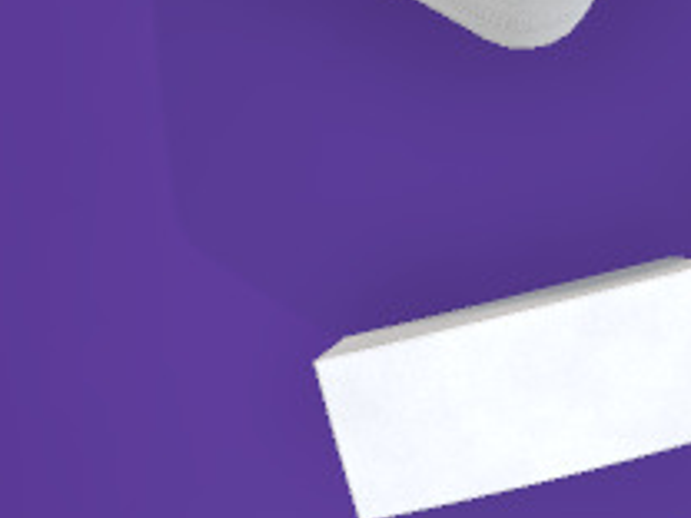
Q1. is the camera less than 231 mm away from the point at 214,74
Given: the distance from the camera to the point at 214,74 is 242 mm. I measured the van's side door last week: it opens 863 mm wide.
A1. No.

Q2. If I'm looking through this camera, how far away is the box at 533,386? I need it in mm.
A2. Approximately 182 mm.

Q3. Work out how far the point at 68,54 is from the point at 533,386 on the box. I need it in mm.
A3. Approximately 185 mm.

